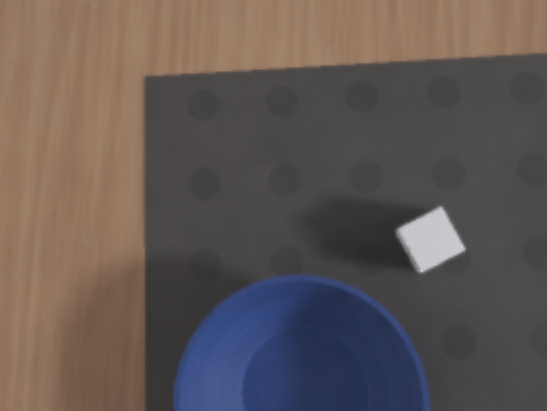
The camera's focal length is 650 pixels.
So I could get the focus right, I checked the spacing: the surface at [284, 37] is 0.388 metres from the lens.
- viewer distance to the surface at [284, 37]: 0.388 metres
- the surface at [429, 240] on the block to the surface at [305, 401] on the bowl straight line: 0.114 metres
